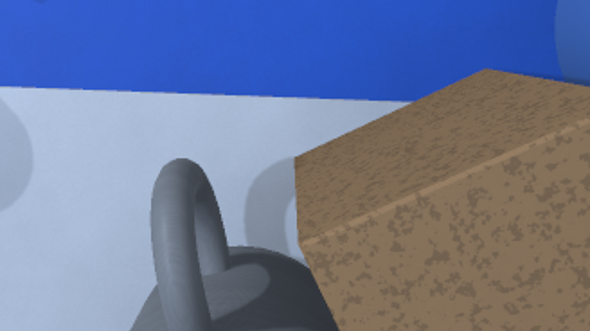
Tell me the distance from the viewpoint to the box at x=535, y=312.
approx. 0.13 metres
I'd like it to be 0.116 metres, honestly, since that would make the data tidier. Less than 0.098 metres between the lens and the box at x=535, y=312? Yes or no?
no
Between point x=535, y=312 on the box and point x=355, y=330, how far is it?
approx. 0.031 metres
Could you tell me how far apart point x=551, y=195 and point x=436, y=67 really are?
approx. 0.097 metres
